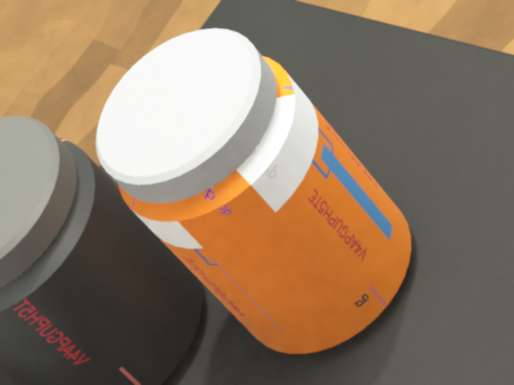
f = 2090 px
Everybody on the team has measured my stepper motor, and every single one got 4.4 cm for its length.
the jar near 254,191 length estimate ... 12.5 cm
